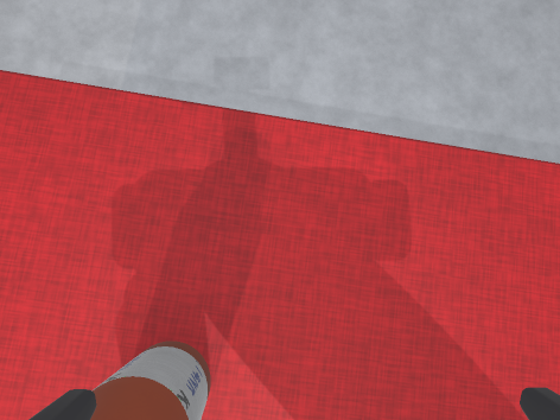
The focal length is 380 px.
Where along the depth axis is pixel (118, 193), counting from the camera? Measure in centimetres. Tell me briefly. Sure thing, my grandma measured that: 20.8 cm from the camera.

According to the information above, 20.8 cm.

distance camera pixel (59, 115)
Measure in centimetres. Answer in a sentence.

The camera is 21.2 cm from pixel (59, 115).

